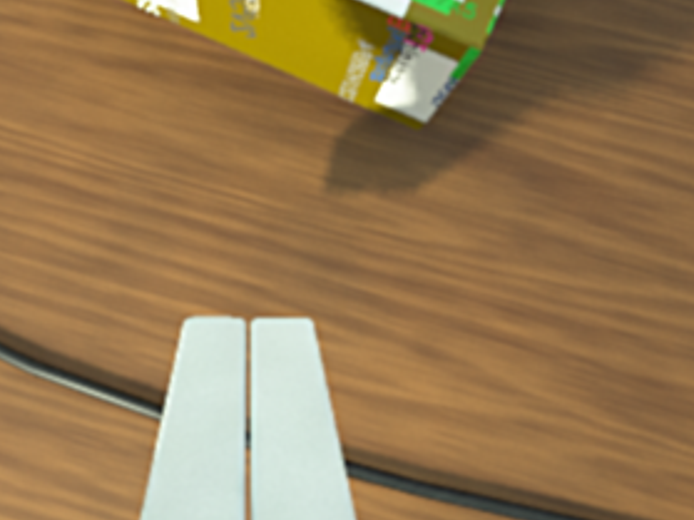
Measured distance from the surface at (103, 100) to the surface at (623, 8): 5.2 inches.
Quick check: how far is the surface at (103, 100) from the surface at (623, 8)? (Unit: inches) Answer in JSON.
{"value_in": 5.2}

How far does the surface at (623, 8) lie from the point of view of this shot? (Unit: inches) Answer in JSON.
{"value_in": 6.4}

